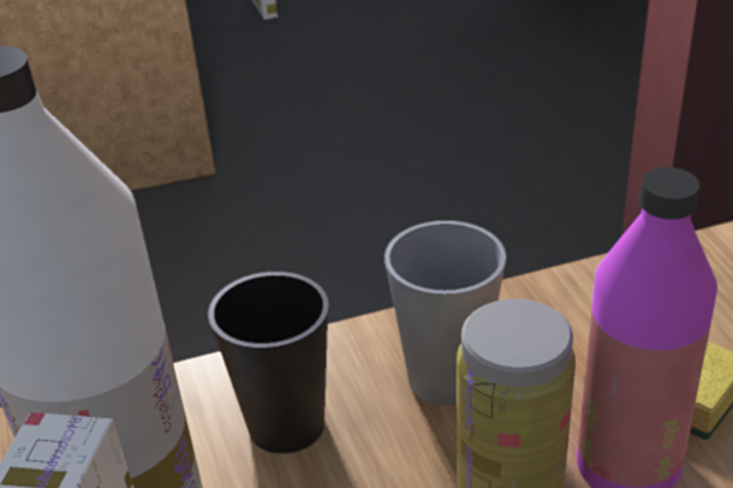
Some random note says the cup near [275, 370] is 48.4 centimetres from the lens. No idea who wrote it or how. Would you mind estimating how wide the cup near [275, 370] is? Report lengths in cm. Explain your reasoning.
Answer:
Depth ~ 66.9 cm
Edge pixels: (224, 362), (326, 362)
Size in pixels = 326 - 224 = 102 px
Focal length ~ 1090 px
Actual size = depth * size in pixels / focal length = 66.9 * 102 / 1090 = 6.3 cm
